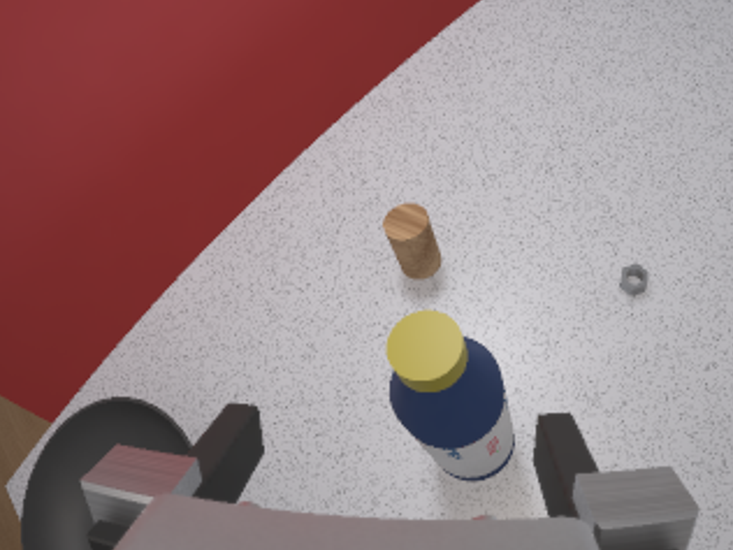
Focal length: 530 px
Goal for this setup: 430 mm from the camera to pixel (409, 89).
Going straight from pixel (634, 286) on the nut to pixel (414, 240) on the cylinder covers 157 mm.
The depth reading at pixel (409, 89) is 529 mm.
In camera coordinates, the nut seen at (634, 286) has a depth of 329 mm.
